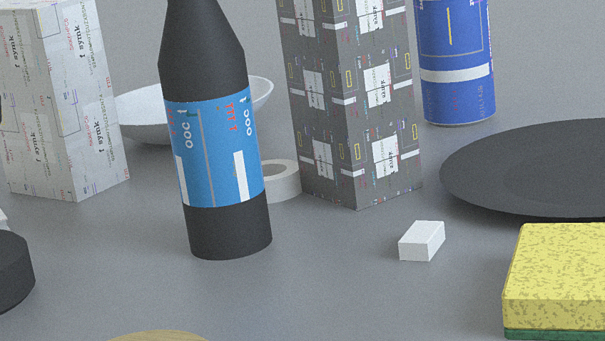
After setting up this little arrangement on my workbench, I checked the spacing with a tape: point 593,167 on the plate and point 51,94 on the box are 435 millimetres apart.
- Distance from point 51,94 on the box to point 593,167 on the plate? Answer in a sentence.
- No need to estimate: it's 435 millimetres.
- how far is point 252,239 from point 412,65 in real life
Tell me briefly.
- Straight line: 525 millimetres.
